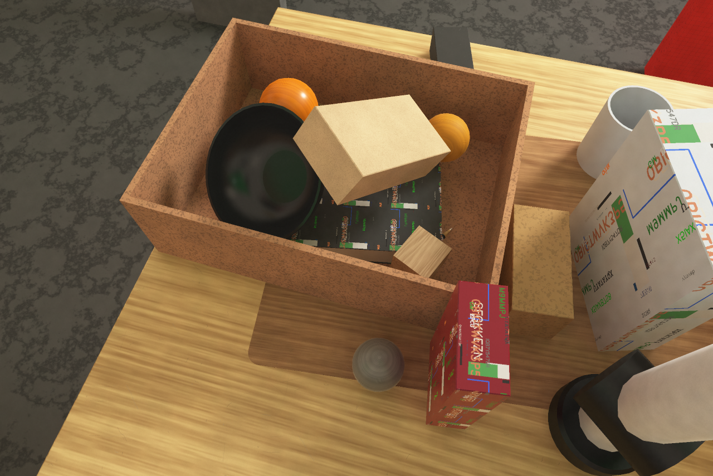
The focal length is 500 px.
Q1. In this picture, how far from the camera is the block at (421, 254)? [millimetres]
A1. Roughly 559 millimeters.

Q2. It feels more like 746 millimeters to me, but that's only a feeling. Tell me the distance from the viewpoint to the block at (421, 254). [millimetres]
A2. Roughly 559 millimeters.

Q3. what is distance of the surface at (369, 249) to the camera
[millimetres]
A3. Roughly 598 millimeters.

